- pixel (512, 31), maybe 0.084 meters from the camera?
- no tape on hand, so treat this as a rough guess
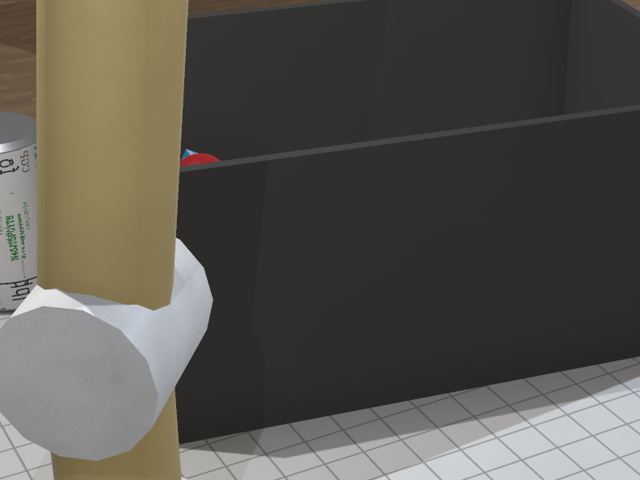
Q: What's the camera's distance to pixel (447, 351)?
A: Roughly 0.84 meters.
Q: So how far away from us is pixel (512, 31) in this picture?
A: Roughly 1.048 meters.
